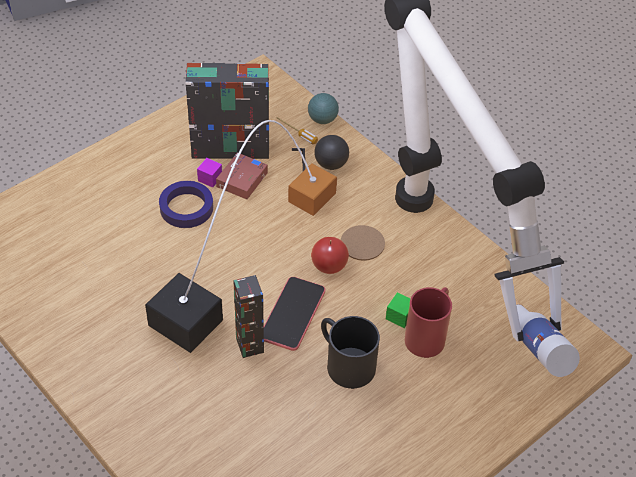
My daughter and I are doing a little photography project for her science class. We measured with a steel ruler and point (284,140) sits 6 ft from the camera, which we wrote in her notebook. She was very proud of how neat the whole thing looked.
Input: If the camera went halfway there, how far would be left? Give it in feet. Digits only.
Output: 3
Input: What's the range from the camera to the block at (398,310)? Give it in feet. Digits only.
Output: 5
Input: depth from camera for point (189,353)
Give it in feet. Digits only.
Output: 5
